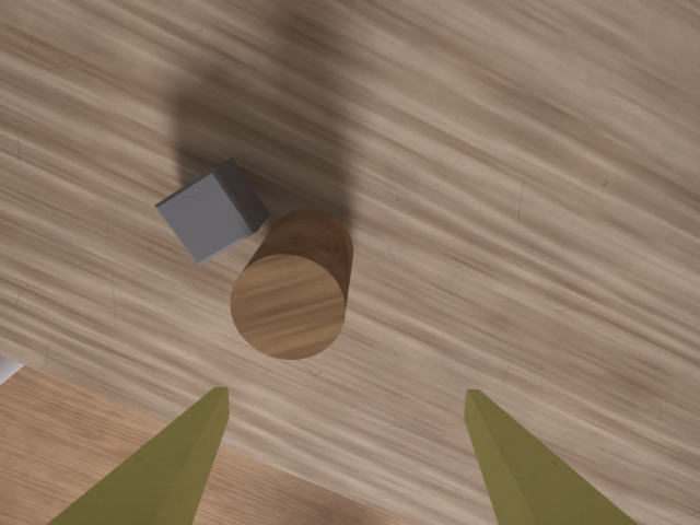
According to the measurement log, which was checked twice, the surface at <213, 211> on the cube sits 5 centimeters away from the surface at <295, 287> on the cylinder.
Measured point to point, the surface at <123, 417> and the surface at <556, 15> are 121 centimeters apart.
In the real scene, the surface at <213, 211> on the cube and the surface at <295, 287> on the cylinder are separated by 5 centimeters, point to point.
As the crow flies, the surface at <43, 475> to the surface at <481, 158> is 139 centimeters.
